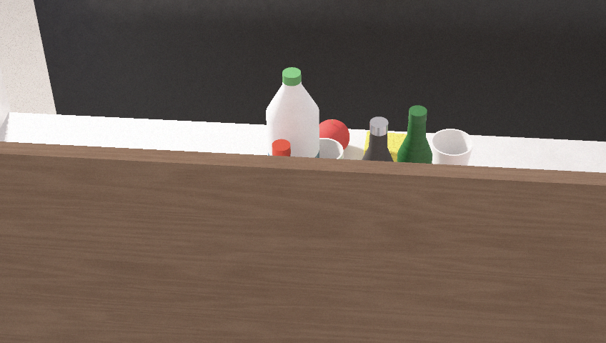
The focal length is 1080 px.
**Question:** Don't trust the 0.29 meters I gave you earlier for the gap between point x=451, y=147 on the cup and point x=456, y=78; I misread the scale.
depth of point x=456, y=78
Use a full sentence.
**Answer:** Along the camera's viewing axis, point x=456, y=78 is 2.37 meters out.

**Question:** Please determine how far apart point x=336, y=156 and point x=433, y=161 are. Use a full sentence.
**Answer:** Measured in 3D, the distance from point x=336, y=156 to point x=433, y=161 is 0.18 meters.

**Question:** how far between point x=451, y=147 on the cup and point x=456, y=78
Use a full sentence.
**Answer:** Between point x=451, y=147 on the cup and point x=456, y=78, the distance is 0.42 meters.

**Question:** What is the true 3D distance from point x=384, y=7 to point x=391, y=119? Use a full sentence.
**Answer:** The 3D distance between point x=384, y=7 and point x=391, y=119 comes to 0.3 meters.

